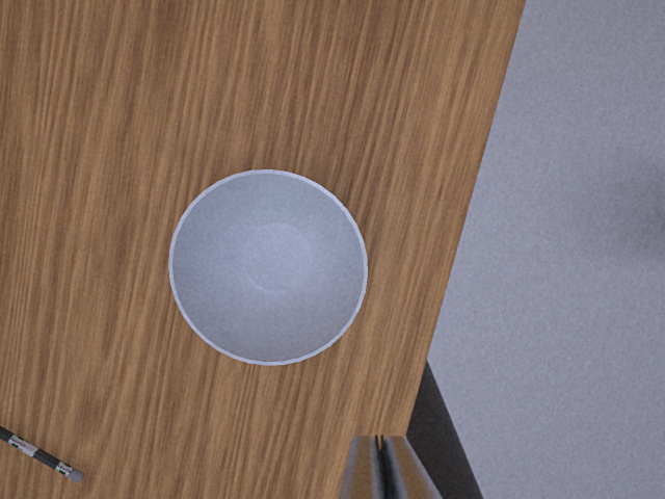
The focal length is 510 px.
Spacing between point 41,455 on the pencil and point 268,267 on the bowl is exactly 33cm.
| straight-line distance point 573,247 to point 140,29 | 132.9cm |
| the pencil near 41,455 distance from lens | 55.6cm |
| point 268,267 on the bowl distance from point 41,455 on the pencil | 33cm |
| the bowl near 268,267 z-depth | 51.8cm |
